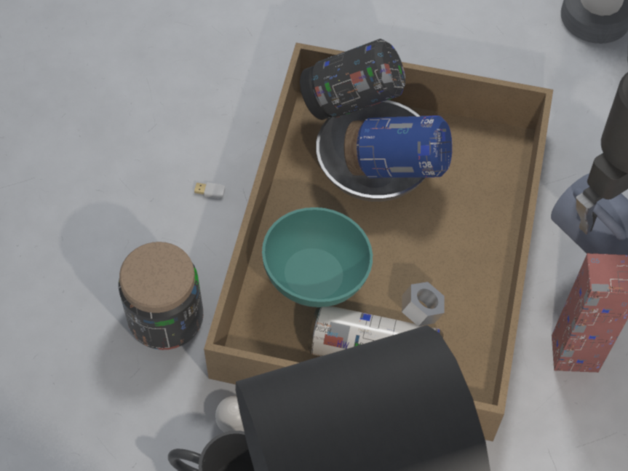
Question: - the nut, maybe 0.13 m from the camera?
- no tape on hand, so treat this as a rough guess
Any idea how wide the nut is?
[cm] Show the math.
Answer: Distance from the camera ≈ 120.3 cm
Edge pixels: (407, 290), (439, 317)
Size in the image = √((439 − 407)² + (317 − 290)²) = 42 px
Focal length ≈ 1180 px
True size = distance from the camera × size in the image / focal length = 120.3 × 42 / 1180 = 4.3 cm
